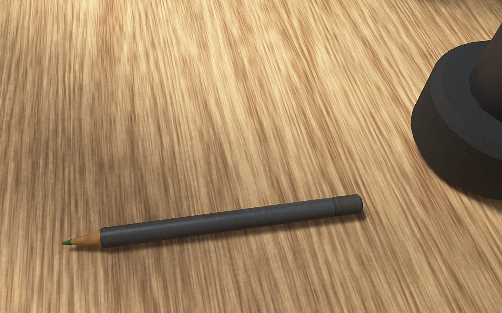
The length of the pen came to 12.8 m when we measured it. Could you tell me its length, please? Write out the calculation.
12.8 m can't be right, so I'll go by the picture.
Distance from the camera ≈ 18.3 cm
Opposite edges: (62, 243), (362, 203)
Apparent span = √((362 - 62)² + (243 - 203)²) = 303 px
Focal length ≈ 430 px
Physical span = distance from the camera · apparent span / focal length = 18.3 · 303 / 430 = 12.9 cm
